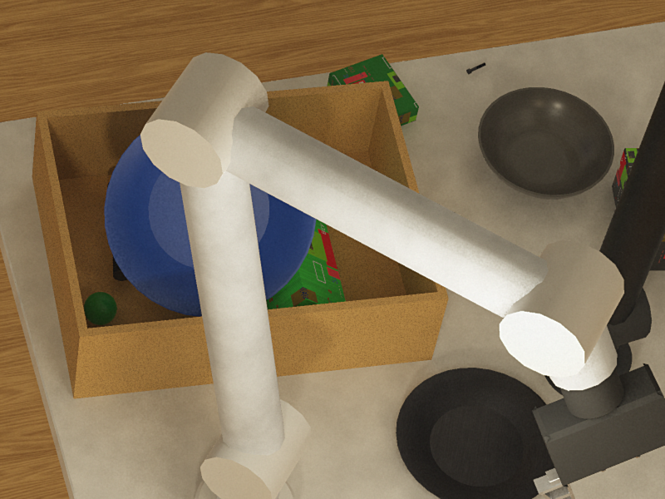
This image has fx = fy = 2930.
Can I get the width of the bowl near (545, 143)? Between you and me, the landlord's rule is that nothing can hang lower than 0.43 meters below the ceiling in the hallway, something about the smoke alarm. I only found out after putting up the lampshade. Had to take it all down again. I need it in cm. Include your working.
Distance ≈ 339.6 cm
Edge pixels: (479, 143), (613, 143)
Apparent size = 613 − 479 = 134 px
Physical size = distance × apparent size ÷ focal length = 339.6 × 134 ÷ 2930 = 15.5 cm
